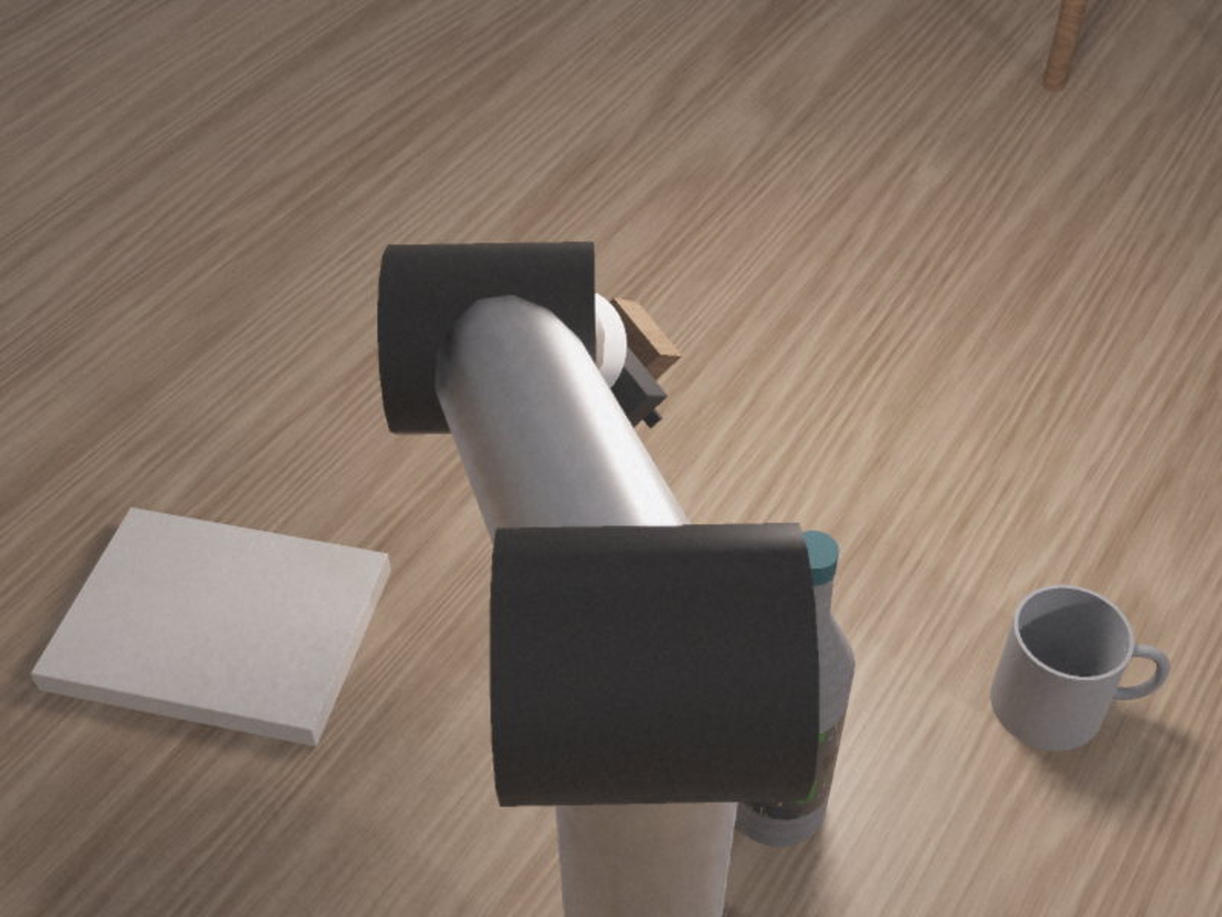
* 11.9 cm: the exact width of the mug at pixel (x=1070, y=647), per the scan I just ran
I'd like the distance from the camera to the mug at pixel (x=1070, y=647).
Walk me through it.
Physical size = 11.9 cm (from the question)
Edge pixels: (1006, 728), (1121, 612)
Size in pixels = √((1121 - 1006)² + (728 - 612)²) = 163 px
Focal length ≈ 1450 px
Depth = focal length · physical size / size in pixels = 1450 · 11.9 / 163 = 105.9 cm
